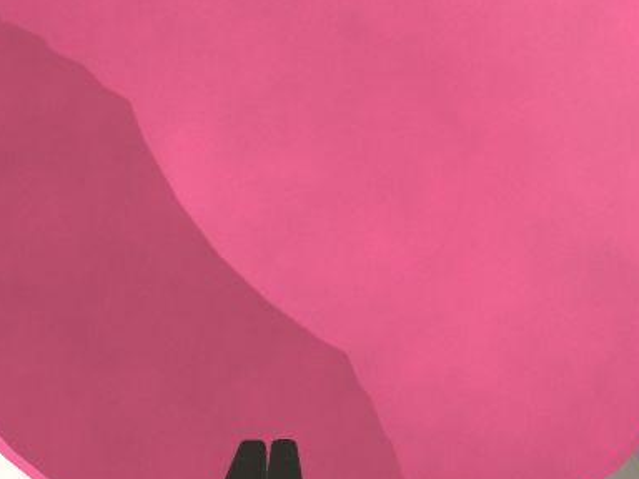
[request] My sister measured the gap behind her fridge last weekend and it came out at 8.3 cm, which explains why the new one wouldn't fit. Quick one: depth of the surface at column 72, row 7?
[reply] around 18 cm
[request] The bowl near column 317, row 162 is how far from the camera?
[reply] around 20.3 cm
